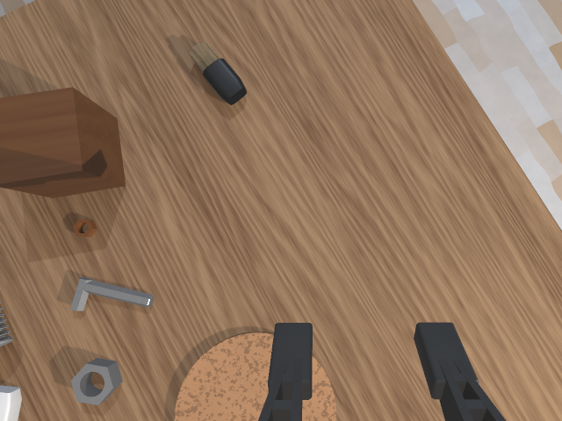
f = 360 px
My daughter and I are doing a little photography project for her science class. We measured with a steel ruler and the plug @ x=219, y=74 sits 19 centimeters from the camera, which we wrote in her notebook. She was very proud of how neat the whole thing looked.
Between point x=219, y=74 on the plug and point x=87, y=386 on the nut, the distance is 16.8 centimeters.
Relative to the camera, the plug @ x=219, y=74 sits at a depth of 19 centimeters.
